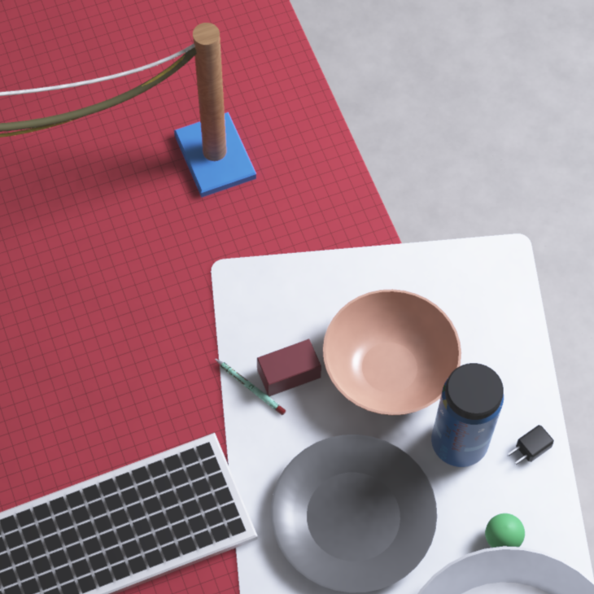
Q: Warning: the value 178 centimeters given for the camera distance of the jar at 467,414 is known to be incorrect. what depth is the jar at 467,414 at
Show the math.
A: True span: about 6.3 cm
Opposite edges: (438, 405), (495, 424)
Apparent span = sqrt((495 - 438)^2 + (424 - 405)^2) = 60 px
Focal length: about 1550 px
Distance = focal length * true span / apparent span = 1550 * 6.3 / 60 = 162.8 cm
